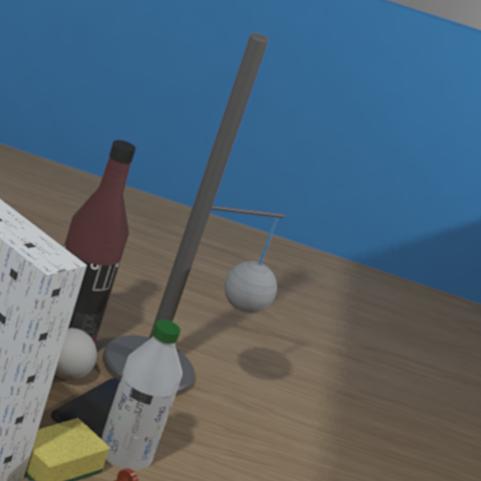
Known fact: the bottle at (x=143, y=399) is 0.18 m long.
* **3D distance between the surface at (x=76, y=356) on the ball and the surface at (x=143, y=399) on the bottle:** 0.16 m
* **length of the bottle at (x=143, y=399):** 0.18 m
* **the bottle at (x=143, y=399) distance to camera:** 1.55 m
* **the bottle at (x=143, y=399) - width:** 0.06 m
